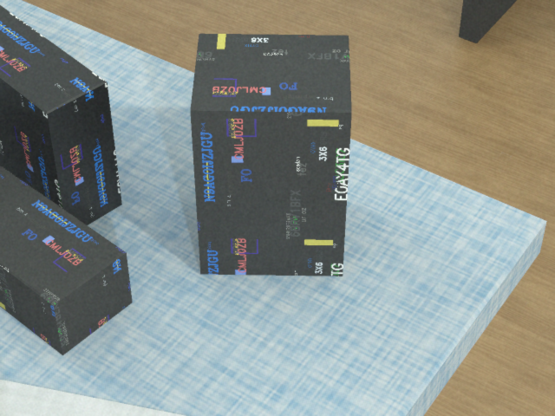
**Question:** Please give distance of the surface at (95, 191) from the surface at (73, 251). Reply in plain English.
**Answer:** I get 6.5cm.

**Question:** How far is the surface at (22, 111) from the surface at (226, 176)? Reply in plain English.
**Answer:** Estimated: 11.5cm.

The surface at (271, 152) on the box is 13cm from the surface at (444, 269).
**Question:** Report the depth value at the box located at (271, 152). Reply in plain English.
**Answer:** 59.3cm.

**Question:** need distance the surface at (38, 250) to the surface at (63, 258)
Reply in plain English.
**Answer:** 1.5cm

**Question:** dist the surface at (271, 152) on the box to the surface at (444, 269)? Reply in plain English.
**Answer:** 13cm, as you mentioned.

